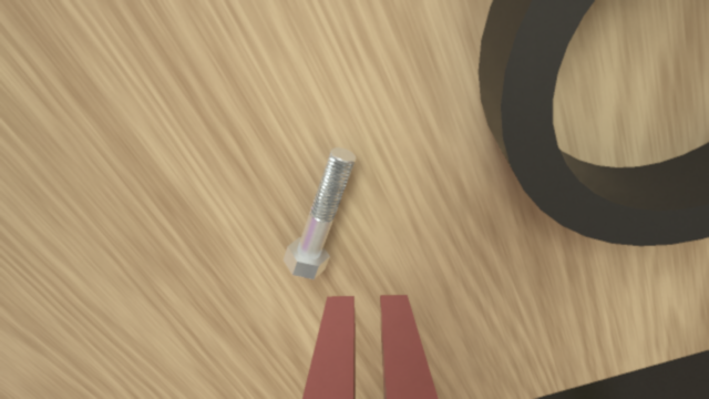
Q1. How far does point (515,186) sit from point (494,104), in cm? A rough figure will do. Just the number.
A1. 4

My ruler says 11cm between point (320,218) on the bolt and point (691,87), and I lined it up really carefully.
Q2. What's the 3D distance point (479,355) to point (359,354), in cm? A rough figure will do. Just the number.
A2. 5

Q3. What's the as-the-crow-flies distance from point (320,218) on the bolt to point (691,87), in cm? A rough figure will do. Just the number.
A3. 11

